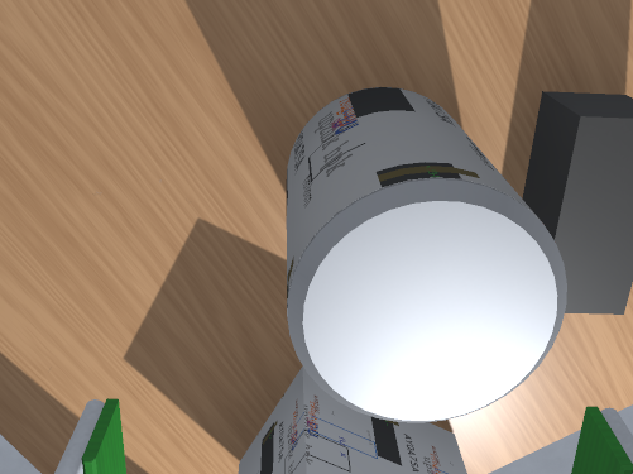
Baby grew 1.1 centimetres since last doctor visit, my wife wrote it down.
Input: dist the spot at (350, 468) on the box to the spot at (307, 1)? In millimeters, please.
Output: ~179 millimetres
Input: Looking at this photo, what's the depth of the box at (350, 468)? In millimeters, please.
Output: ~270 millimetres
